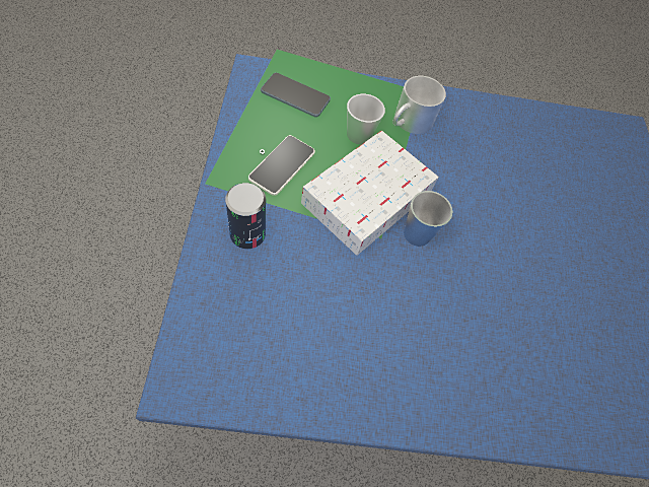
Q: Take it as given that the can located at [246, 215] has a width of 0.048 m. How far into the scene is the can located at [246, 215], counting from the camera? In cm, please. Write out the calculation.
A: Actual size ≈ 4.8 cm (given)
Opposite edges: (227, 215), (265, 215)
Apparent size = 265 − 227 = 38 px
Focal length ≈ 470 px
Distance = focal length × actual size / apparent size = 470 × 4.8 / 38 = 59.4 cm
